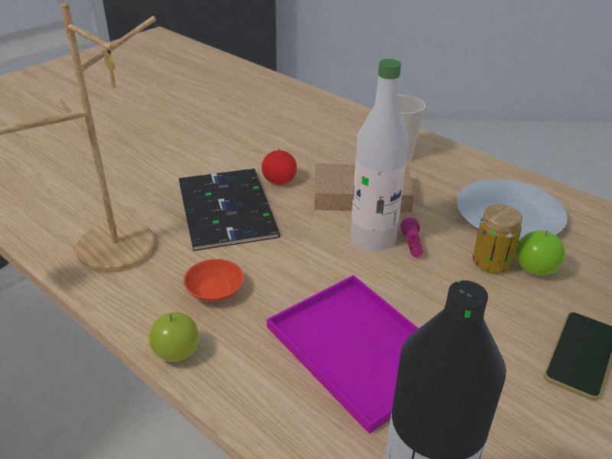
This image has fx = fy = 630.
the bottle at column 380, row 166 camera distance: 0.925m
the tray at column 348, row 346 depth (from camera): 0.852m
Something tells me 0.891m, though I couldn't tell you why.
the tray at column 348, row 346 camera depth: 0.852m
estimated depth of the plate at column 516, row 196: 1.141m
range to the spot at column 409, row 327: 0.873m
